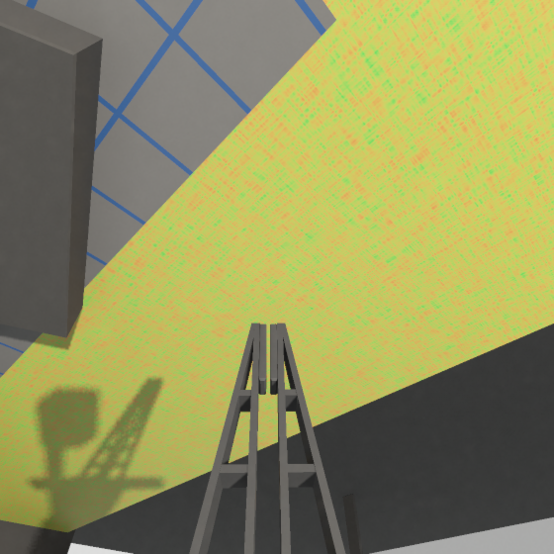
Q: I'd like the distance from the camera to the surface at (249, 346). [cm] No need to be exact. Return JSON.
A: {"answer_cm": 10}
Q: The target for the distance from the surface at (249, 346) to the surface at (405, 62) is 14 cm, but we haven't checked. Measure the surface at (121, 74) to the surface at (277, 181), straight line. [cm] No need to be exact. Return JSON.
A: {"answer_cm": 8}
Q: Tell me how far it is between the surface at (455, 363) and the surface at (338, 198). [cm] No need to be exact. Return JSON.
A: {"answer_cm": 19}
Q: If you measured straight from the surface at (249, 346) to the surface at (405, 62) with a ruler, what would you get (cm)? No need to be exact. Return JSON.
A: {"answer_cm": 13}
